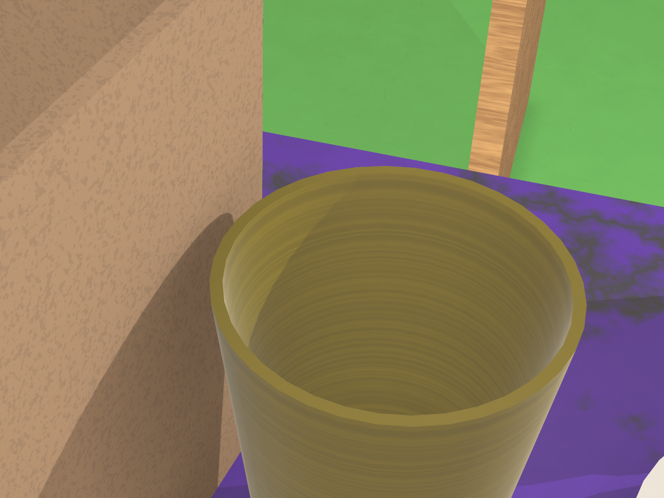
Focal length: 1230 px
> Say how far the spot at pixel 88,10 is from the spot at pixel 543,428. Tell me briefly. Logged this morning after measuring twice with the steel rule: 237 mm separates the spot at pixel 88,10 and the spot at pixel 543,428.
Straight line: 237 mm.
